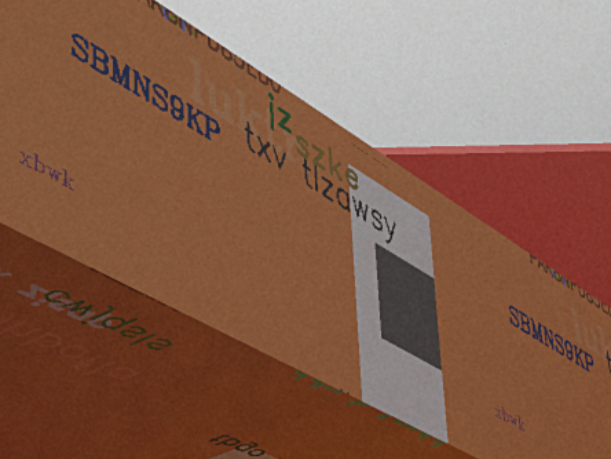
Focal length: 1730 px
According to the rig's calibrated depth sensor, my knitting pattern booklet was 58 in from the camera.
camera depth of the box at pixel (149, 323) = 8 in
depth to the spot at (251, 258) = 8 in
